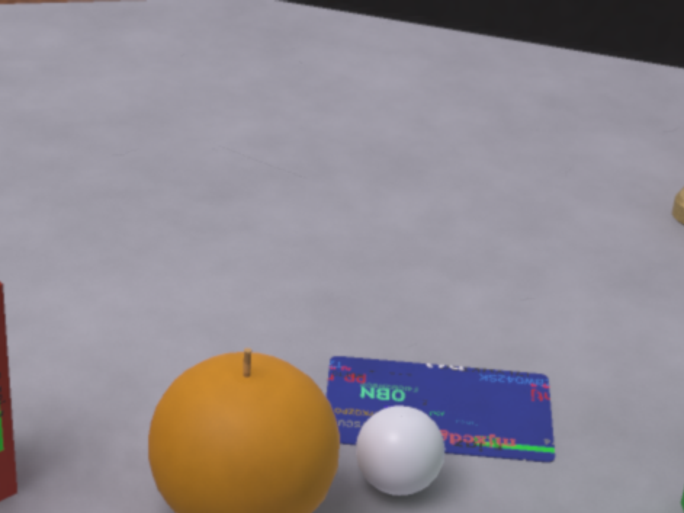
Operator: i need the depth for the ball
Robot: The distance between the lens and the ball is 54.1 cm.
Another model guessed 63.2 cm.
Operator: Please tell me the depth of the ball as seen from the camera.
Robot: The ball is at a depth of 54.1 cm.
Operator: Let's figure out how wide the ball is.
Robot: The physical width of the ball comes out to 3 cm.
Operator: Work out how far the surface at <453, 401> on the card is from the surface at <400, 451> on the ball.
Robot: The surface at <453, 401> on the card and the surface at <400, 451> on the ball are 7 cm apart.
